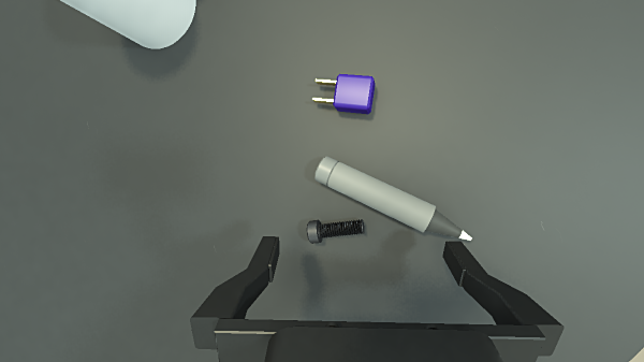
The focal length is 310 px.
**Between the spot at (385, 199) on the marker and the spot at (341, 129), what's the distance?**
Roughly 0.06 metres

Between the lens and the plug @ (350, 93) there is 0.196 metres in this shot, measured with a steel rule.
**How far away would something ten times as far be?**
1.96 metres

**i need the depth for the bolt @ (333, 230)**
Roughly 0.2 metres

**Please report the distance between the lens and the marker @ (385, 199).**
Roughly 0.186 metres

